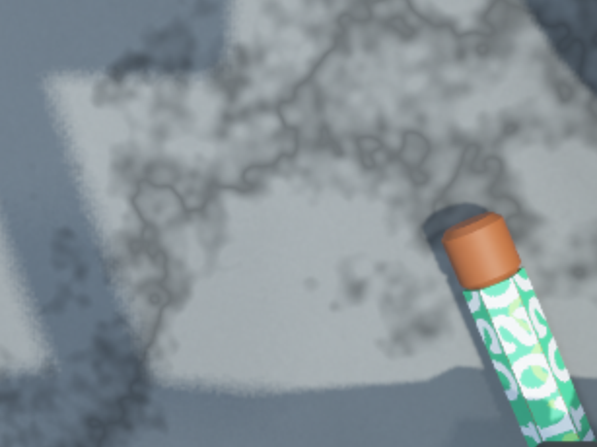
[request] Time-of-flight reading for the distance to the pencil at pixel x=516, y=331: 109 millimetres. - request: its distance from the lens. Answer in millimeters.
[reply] 109 millimetres
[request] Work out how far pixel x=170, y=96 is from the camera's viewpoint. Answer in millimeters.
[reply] 121 millimetres
